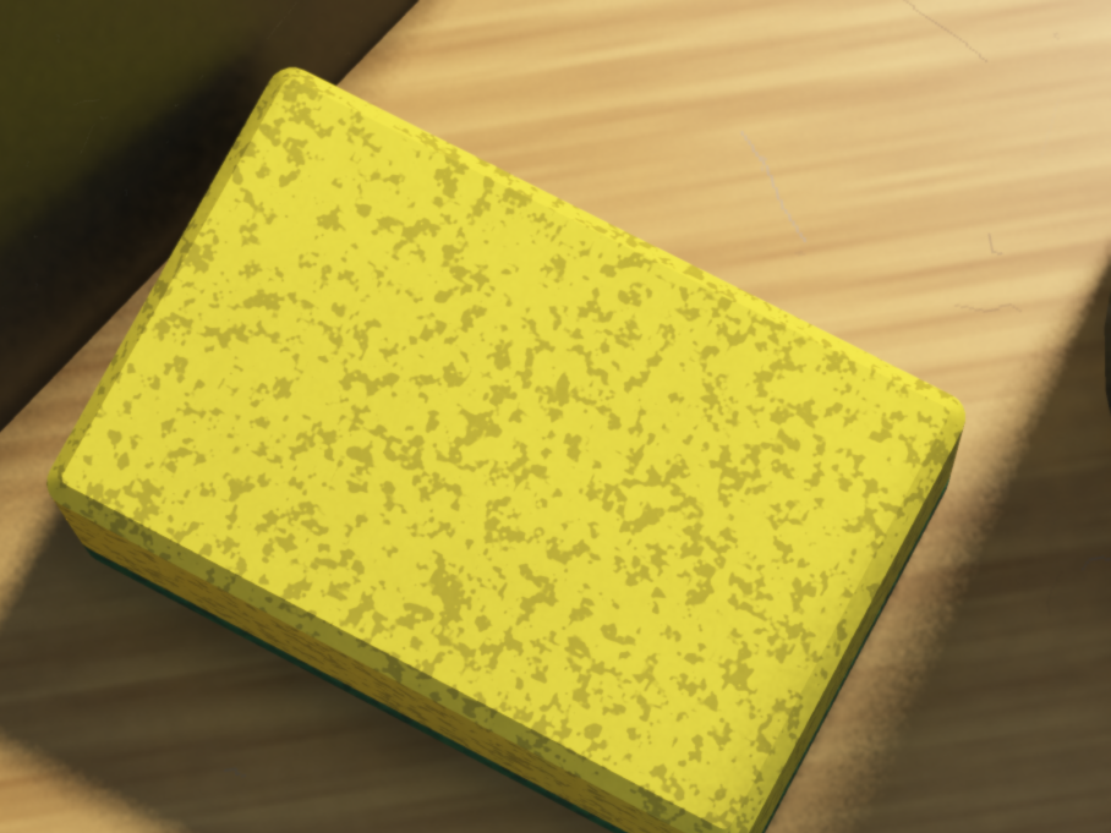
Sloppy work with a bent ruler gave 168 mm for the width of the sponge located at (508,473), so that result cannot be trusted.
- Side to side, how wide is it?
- Something like 62 mm.
